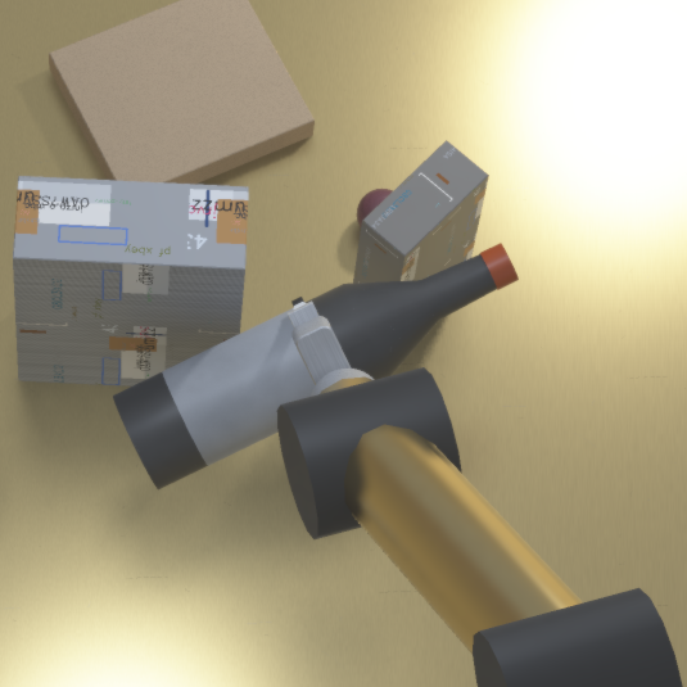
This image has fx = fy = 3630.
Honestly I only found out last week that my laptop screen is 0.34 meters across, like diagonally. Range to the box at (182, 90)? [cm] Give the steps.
Actual size ≈ 16.8 cm
Opposite edges: (83, 134), (278, 54)
Apparent size = √((278 − 83)² + (134 − 54)²) = 211 px
Distance = focal length × actual size / apparent size = 3630 × 16.8 / 211 = 289.0 cm
